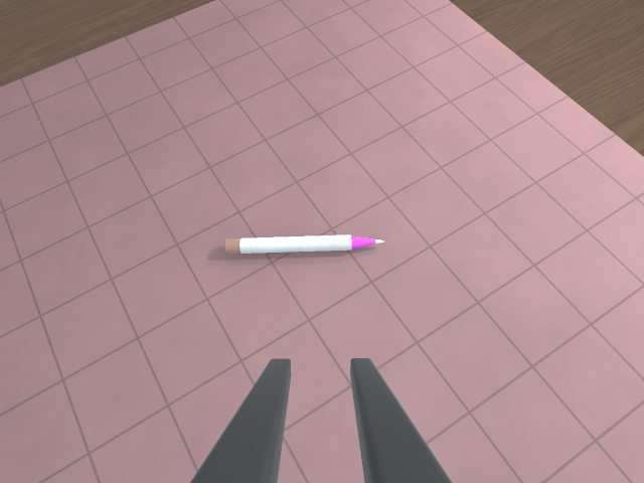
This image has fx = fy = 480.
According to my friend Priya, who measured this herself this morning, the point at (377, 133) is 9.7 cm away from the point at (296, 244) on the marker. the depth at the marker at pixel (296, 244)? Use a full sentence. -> The marker at pixel (296, 244) sits 25.8 cm from the camera.
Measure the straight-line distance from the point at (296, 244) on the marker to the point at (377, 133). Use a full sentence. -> The straight-line distance between the point at (296, 244) on the marker and the point at (377, 133) is 9.7 cm.
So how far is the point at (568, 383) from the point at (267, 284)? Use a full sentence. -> The straight-line distance between the point at (568, 383) and the point at (267, 284) is 15.4 cm.
